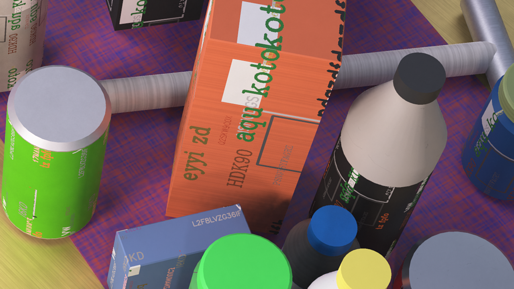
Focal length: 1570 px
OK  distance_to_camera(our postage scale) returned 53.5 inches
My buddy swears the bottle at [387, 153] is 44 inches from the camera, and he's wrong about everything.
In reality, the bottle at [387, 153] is 2.5 inches wide.
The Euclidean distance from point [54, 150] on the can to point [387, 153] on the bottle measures 8.2 inches.
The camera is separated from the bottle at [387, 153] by 38.6 inches.
